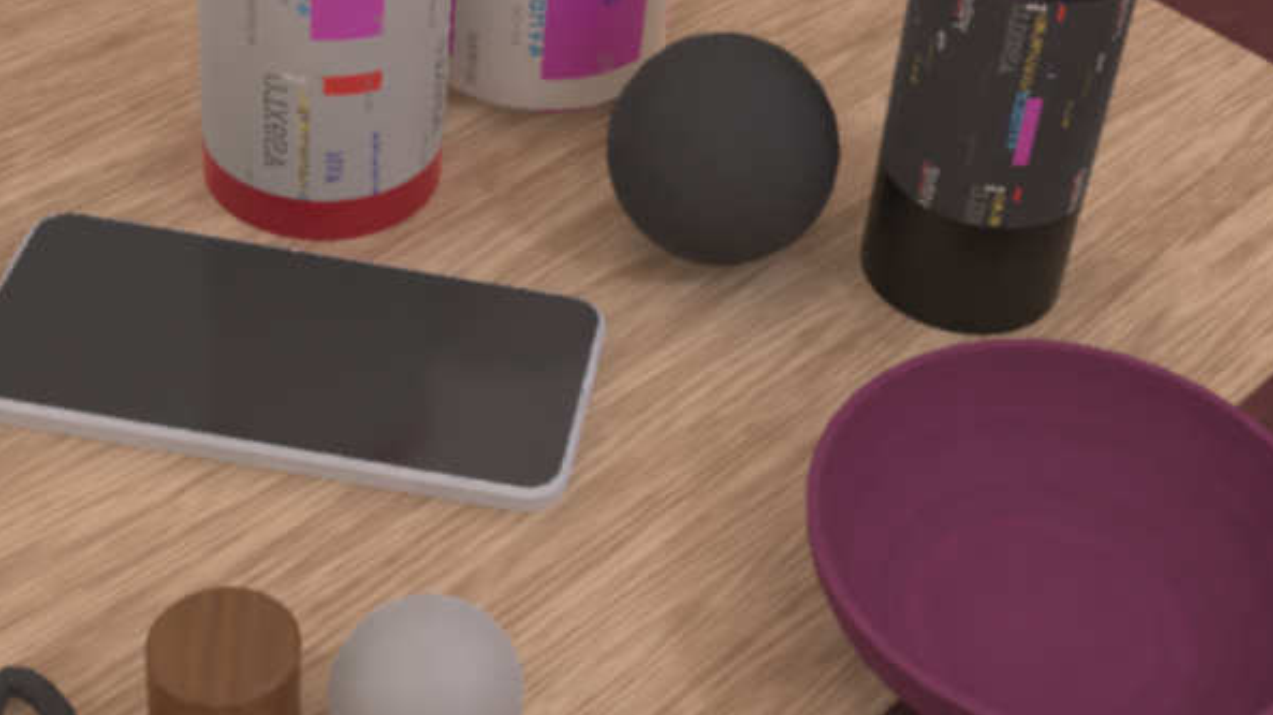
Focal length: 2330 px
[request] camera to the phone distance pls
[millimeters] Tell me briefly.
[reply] 610 millimeters or so.
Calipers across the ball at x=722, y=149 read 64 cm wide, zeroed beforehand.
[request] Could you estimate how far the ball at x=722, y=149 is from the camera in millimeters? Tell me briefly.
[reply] Close to 631 millimeters.
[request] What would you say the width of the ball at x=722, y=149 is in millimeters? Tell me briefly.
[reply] Roughly 64 millimeters. The 64 cm figure must have the wrong number or unit.
